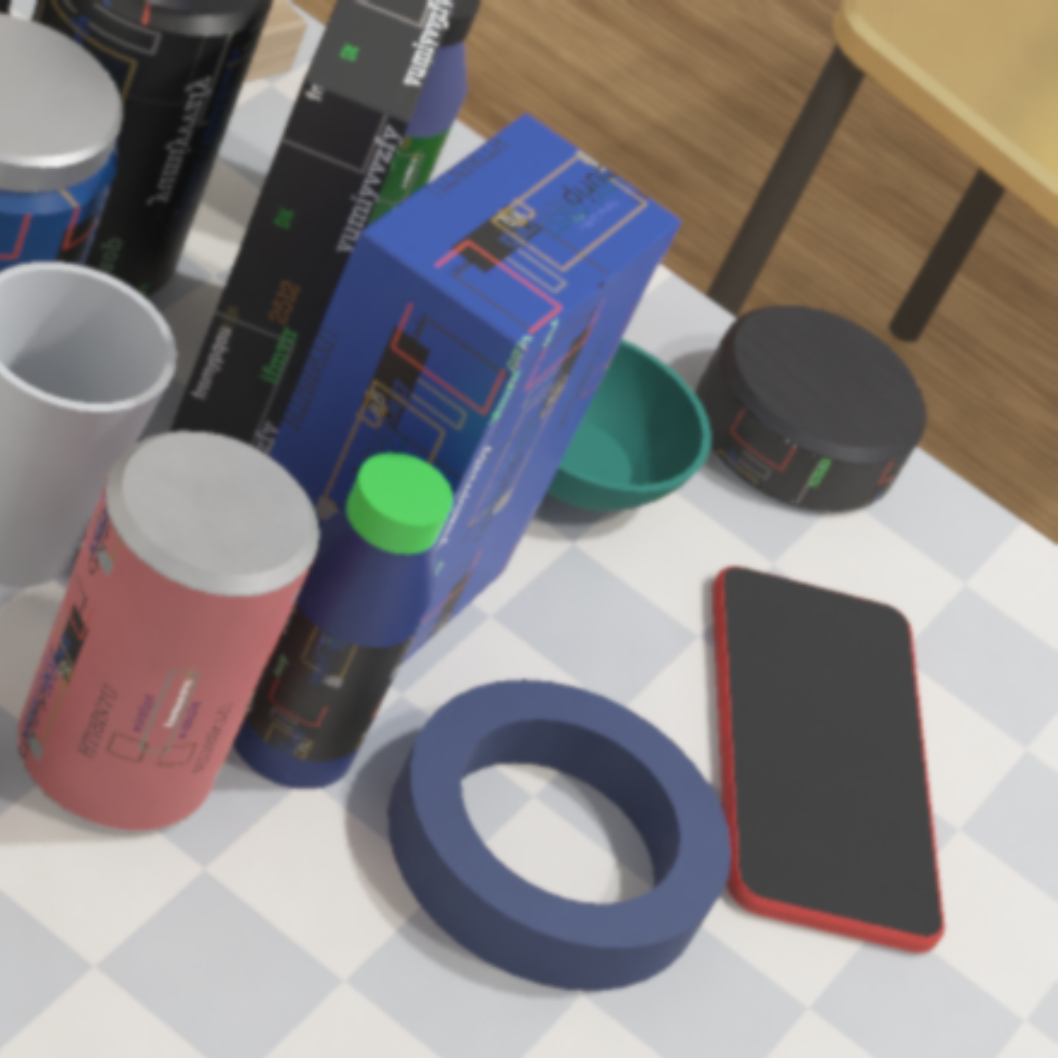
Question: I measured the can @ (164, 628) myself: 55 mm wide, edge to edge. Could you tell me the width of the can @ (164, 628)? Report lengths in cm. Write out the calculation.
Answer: Real size: about 5.5 cm (as stated)
No estimate is needed, so the answer is 5.5 cm.
